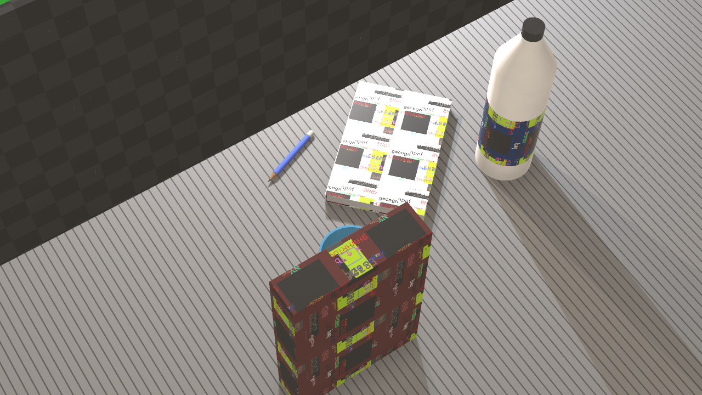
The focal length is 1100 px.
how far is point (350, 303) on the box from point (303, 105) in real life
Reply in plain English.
Around 1.07 metres.
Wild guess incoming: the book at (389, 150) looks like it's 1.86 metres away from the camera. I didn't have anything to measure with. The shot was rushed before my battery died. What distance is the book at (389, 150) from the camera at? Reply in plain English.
Roughly 1.71 metres from the viewpoint.
